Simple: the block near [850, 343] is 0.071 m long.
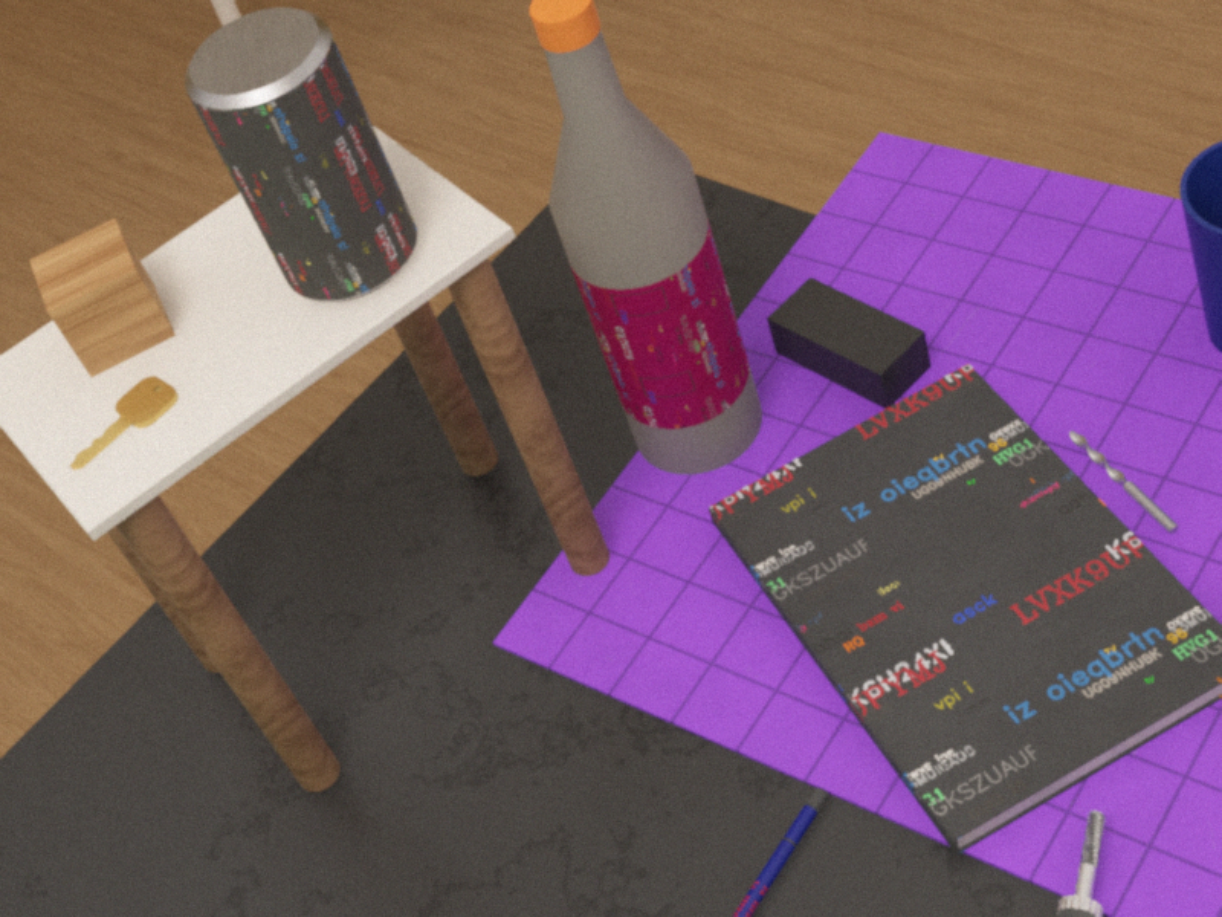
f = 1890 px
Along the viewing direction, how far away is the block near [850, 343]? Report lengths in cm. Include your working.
Actual size = 7.1 cm (your figure)
Opposite edges: (779, 305), (919, 377)
Size in pixels = sqrt((919 - 779)^2 + (377 - 305)^2) = 157 px
Depth = focal length * actual size / size in pixels = 1890 * 7.1 / 157 = 85.5 cm
